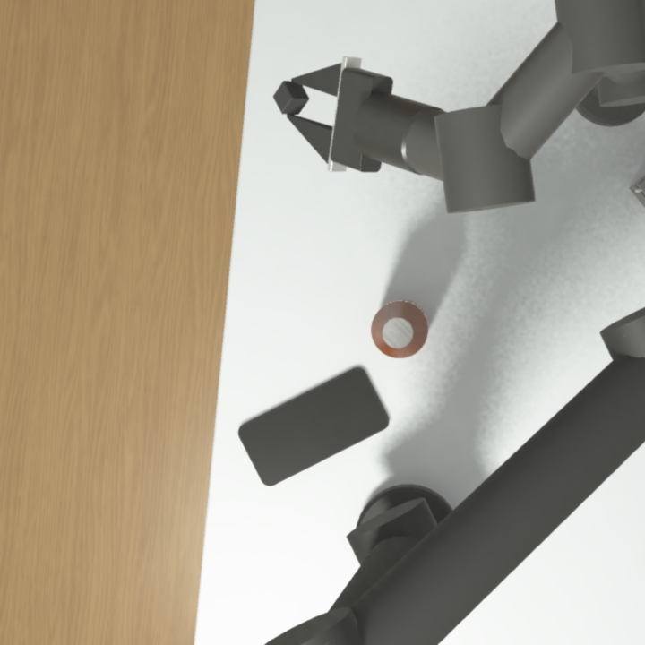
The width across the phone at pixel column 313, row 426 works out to 0.08 meters.
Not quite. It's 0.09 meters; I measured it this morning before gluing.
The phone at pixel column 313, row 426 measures 0.09 meters across.
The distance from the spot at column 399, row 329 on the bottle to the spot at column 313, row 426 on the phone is 0.31 meters.
